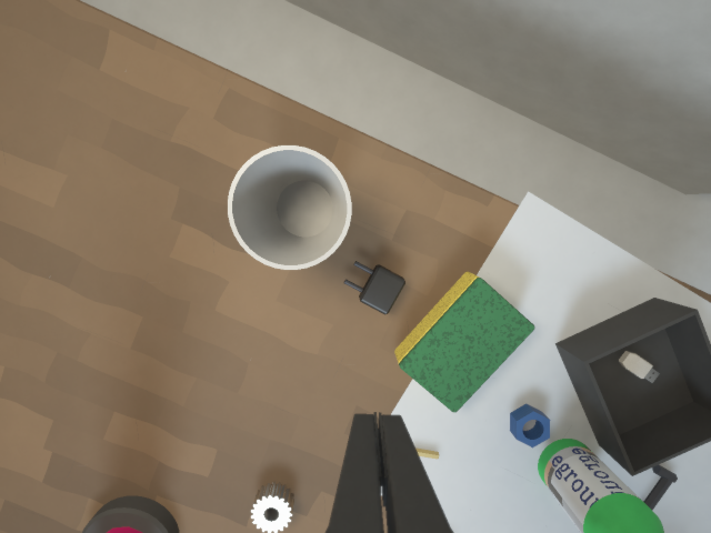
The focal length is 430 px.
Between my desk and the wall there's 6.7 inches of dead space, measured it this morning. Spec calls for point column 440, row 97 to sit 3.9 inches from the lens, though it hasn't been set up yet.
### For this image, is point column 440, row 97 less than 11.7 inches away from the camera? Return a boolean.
false

